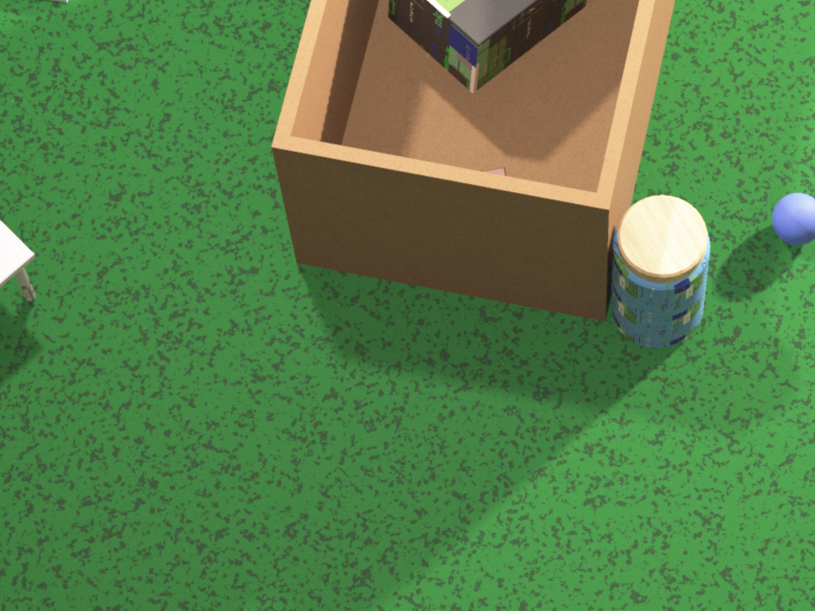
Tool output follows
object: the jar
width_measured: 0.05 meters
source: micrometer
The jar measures 0.05 meters across.
